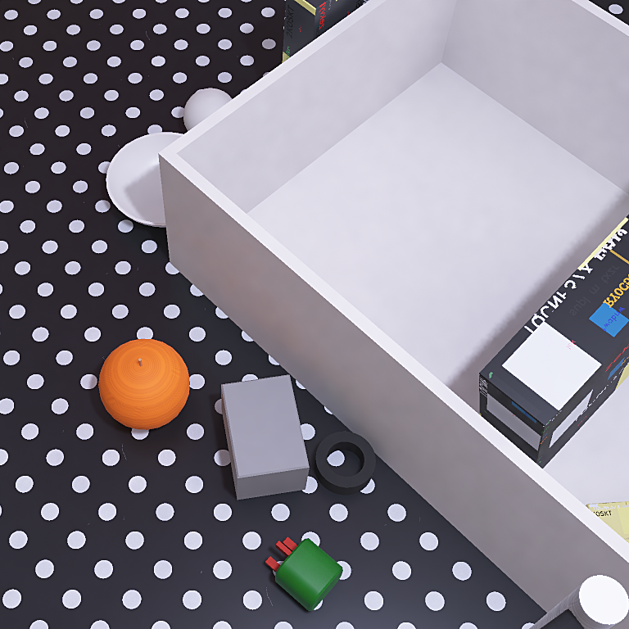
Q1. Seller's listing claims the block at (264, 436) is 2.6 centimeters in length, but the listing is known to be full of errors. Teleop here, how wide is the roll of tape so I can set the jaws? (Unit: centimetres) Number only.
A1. 5.1

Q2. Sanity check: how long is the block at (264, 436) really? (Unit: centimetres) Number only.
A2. 9.8

